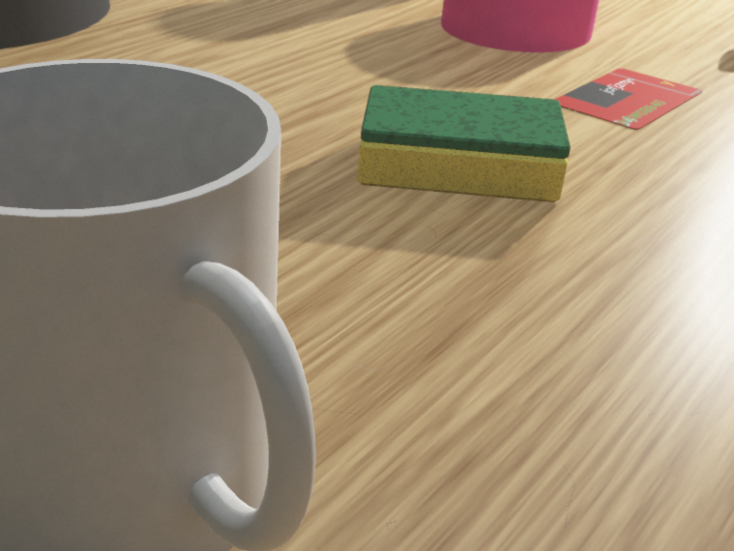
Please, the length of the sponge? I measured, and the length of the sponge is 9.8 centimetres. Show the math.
Real span = 9.8 cm (your figure)
Answer: 9.8 cm
